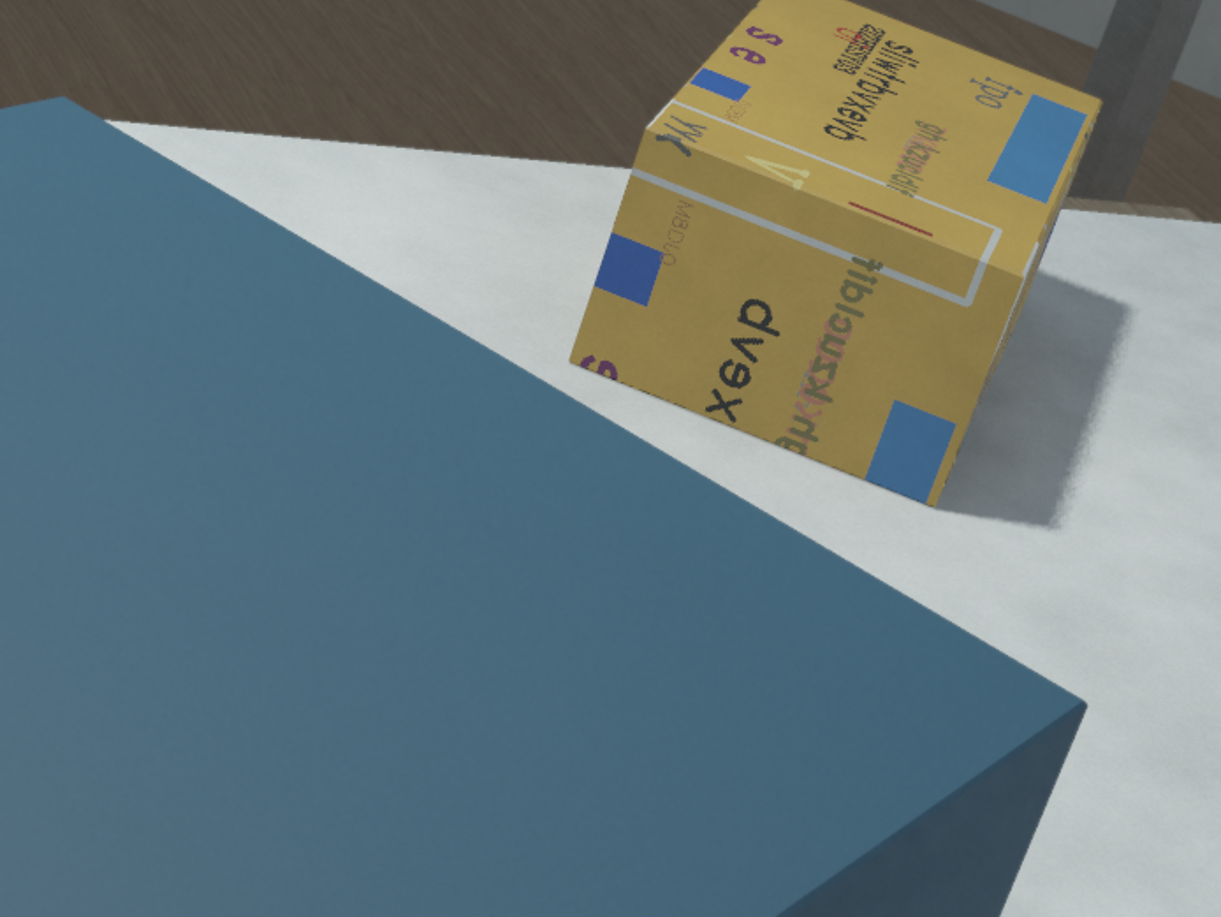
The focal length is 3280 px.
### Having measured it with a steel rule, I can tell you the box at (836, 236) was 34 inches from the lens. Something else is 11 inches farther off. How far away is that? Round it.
45 inches.

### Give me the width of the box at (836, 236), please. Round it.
Around 4 inches.

